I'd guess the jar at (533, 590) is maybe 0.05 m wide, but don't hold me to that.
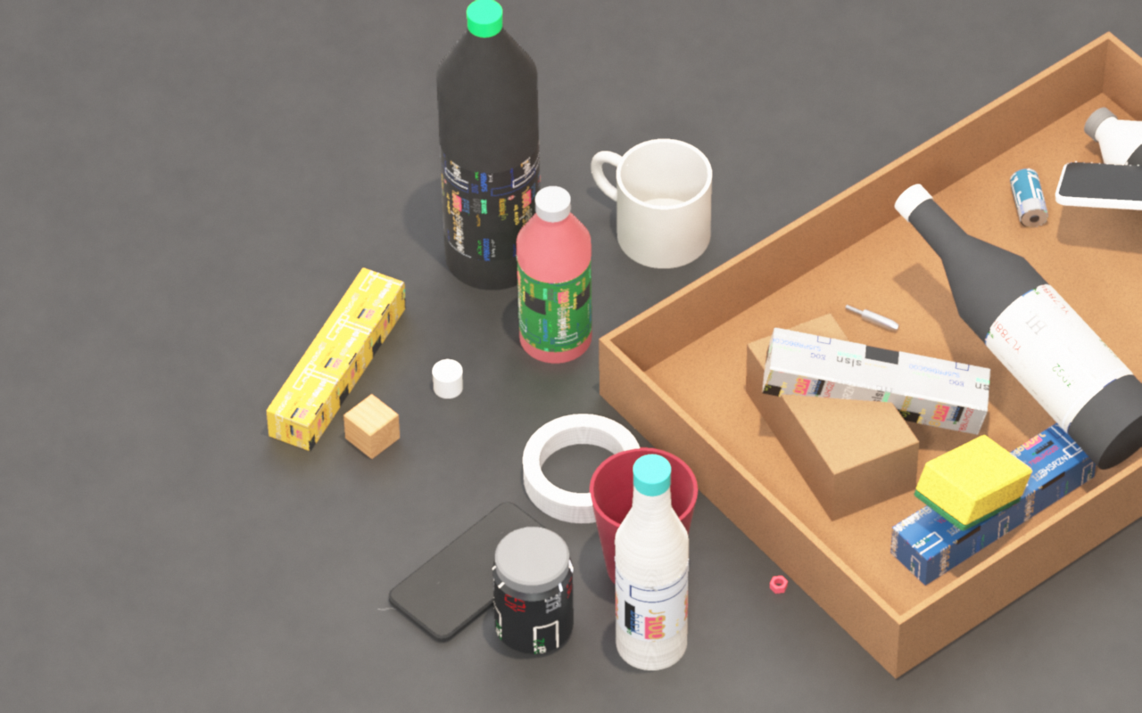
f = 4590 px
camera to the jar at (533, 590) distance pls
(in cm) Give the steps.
True size ≈ 6.5 cm
Edges: (494, 591), (572, 588)
Size in pixels = sqrt((572 - 494)^2 + (591 - 588)^2) = 78 px
Depth = focal length * true size / size in pixels = 4590 * 6.5 / 78 = 382.5 cm
